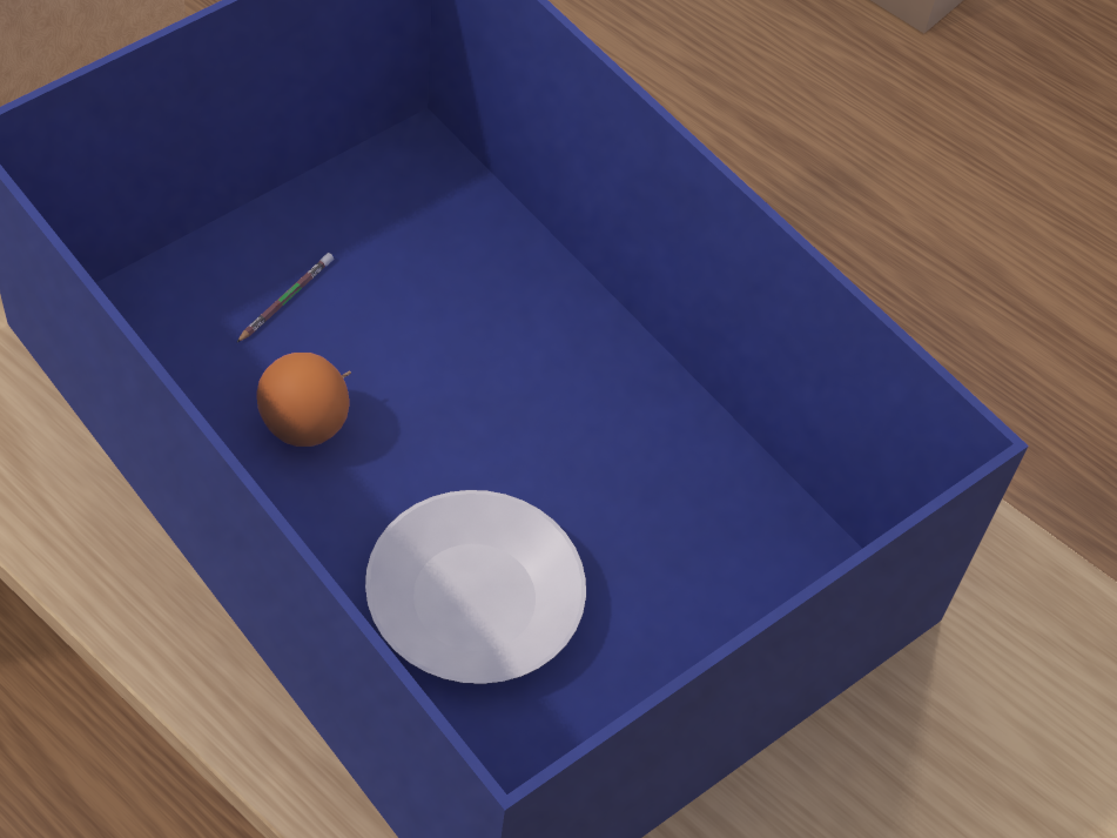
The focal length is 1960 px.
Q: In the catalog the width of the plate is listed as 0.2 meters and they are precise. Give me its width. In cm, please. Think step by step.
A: Real size ≈ 20.0 cm (from the question)
No estimate is needed, so the answer is 20.0 cm.
